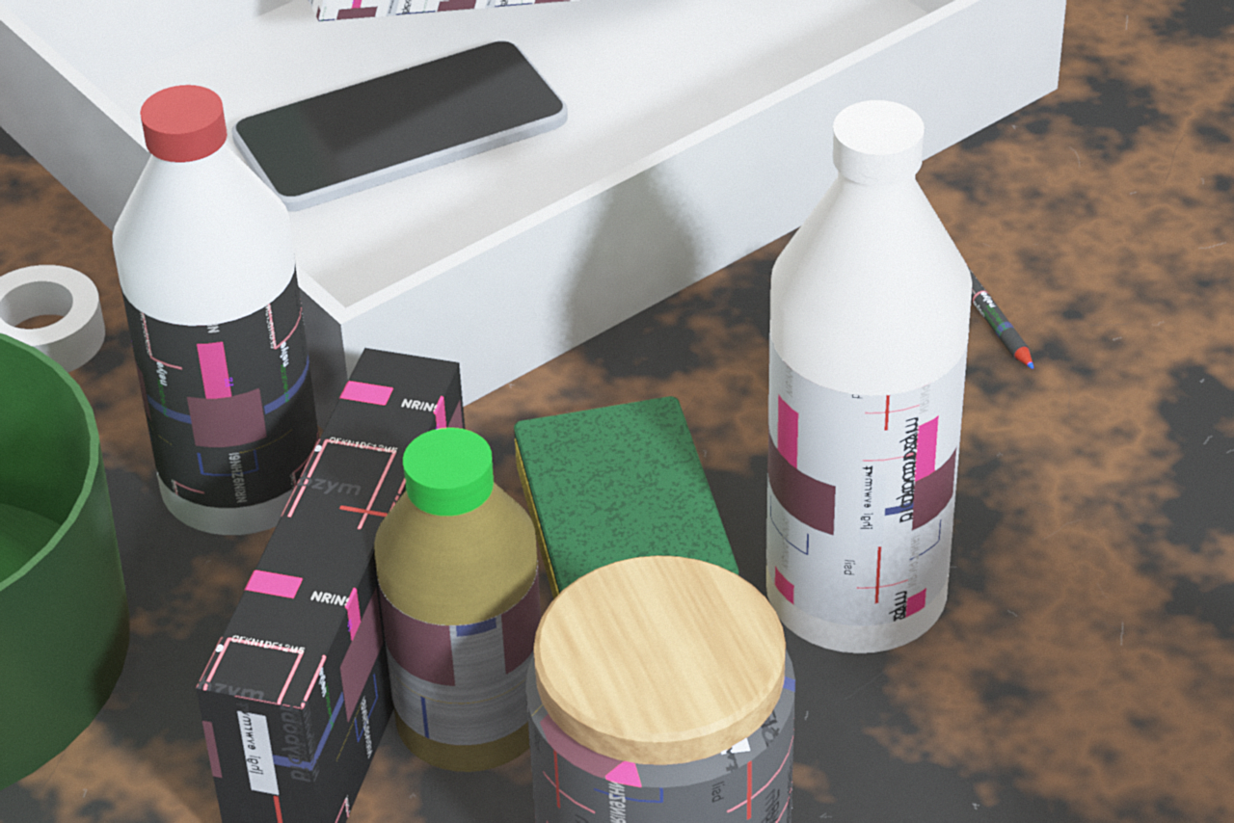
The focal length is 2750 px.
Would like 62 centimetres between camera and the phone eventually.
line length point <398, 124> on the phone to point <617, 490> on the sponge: 28 centimetres.
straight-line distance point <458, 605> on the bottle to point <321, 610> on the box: 5 centimetres.
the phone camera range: 128 centimetres.
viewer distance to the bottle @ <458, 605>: 94 centimetres.
